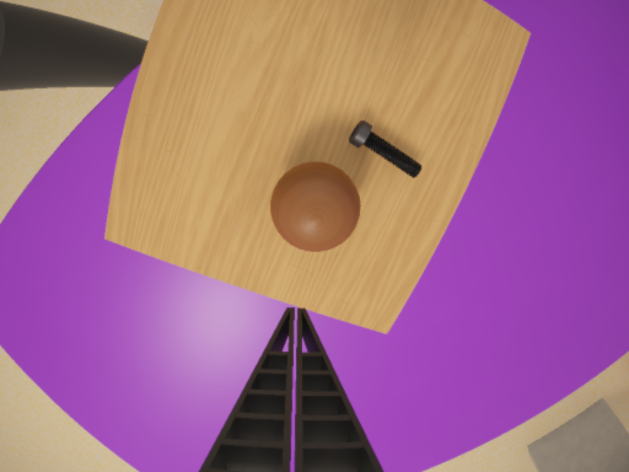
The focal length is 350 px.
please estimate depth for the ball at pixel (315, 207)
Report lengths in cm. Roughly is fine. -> 20 cm
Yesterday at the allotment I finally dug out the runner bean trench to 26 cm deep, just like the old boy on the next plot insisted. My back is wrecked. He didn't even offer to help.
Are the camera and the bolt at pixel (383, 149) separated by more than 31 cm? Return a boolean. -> false
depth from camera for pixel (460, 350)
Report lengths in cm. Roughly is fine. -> 31 cm
